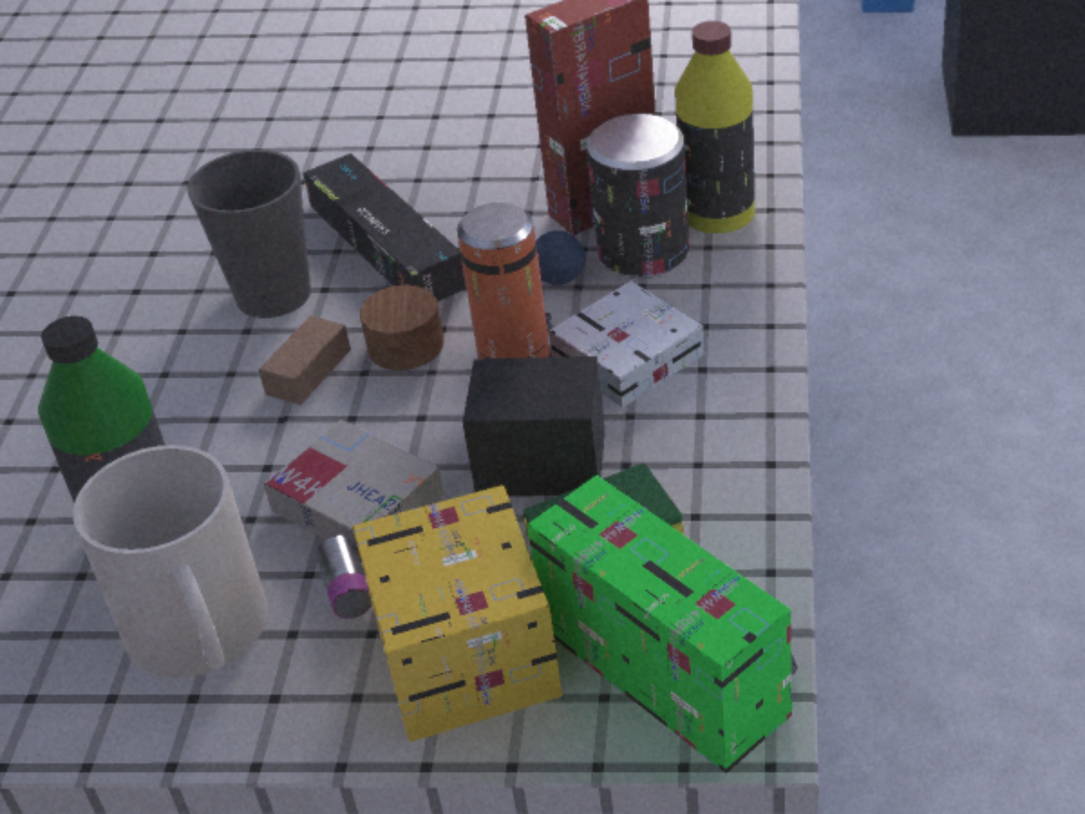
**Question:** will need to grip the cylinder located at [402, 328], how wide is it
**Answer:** approx. 0.06 metres

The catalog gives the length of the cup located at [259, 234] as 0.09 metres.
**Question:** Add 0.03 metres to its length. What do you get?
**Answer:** 0.12 metres

